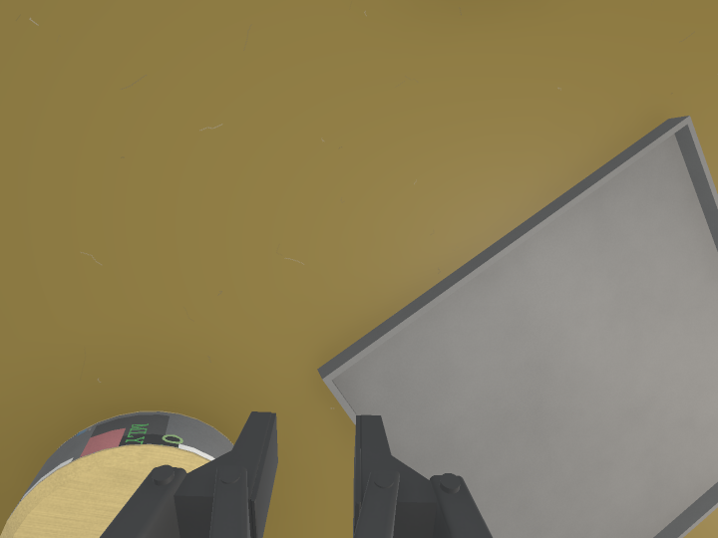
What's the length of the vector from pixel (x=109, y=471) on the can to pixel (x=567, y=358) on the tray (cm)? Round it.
21 centimetres
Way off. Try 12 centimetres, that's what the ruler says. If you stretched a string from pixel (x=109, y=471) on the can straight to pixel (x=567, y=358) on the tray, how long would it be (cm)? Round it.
12 centimetres
